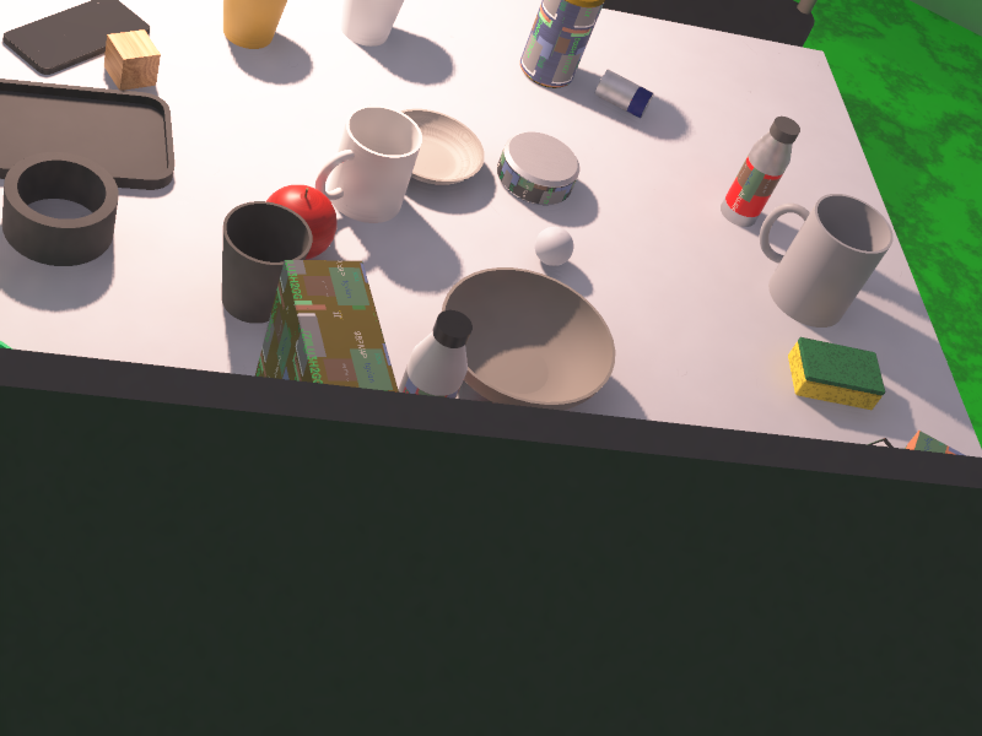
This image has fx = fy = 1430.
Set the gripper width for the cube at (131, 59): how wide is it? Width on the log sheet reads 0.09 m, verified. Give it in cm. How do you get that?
True size ≈ 9.0 cm (from the question)
No estimate is needed, so the answer is 9.0 cm.
